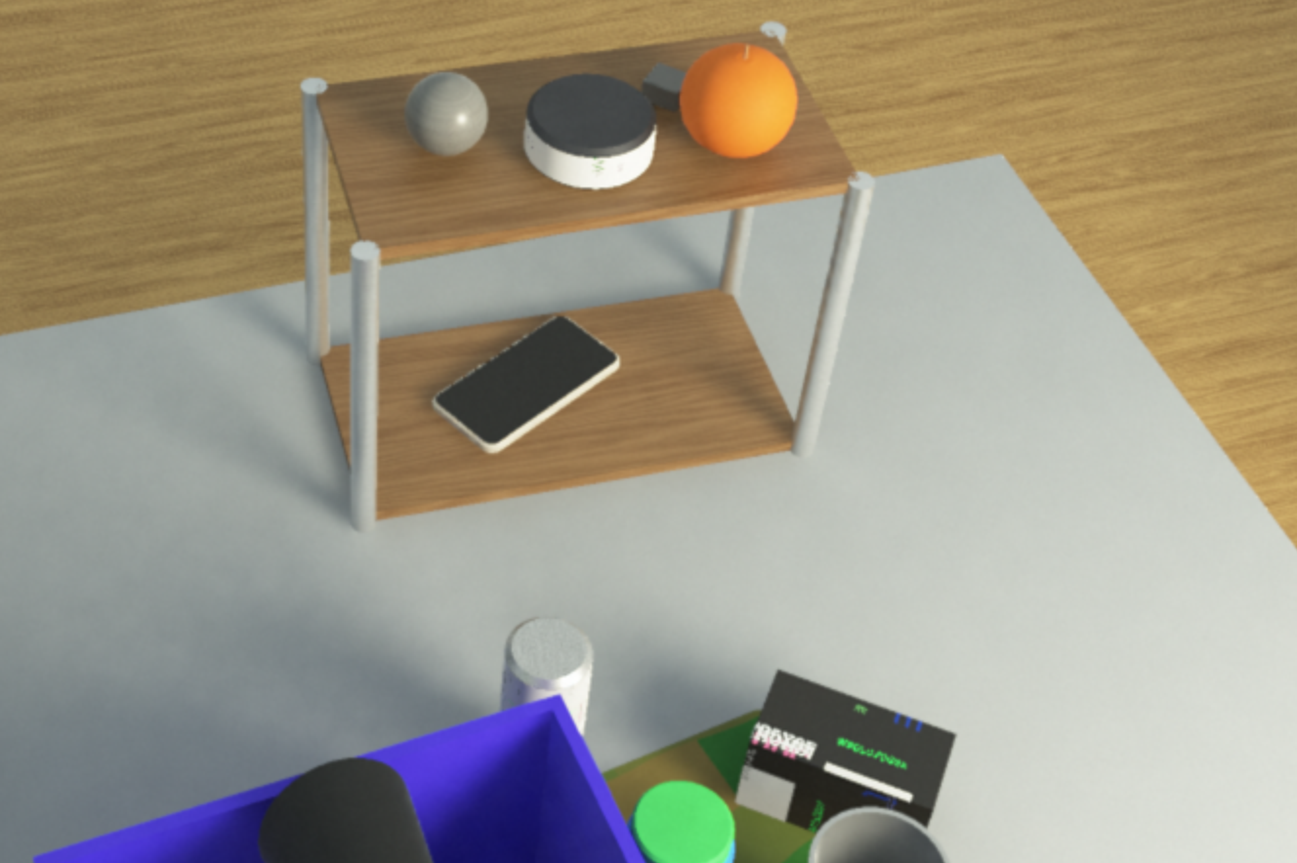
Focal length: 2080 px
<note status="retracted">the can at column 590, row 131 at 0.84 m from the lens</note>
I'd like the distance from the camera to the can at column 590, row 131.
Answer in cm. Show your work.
Physical size ~ 8.2 cm
Edge pixels: (526, 131), (653, 131)
Size in the image = 653 - 526 = 127 px
Depth = focal length * physical size / size in the image = 2080 * 8.2 / 127 = 134.3 cm
